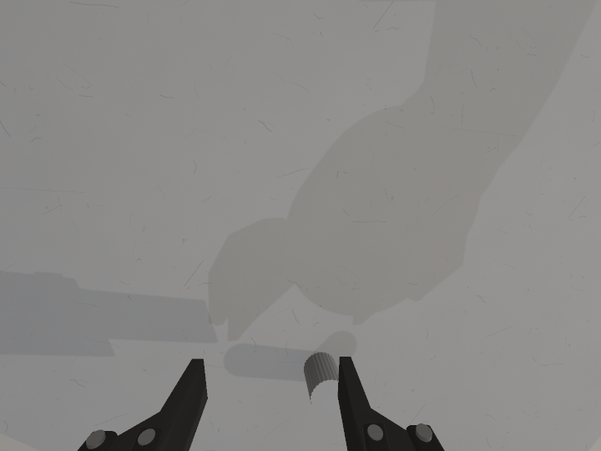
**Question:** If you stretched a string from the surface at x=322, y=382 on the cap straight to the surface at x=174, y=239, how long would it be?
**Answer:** Roughly 0.101 meters

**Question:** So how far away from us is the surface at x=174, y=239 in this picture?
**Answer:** Roughly 0.132 meters

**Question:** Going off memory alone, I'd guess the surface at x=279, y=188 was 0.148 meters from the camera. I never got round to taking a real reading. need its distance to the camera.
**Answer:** Roughly 0.136 meters

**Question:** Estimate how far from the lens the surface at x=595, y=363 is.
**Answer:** Roughly 0.18 meters

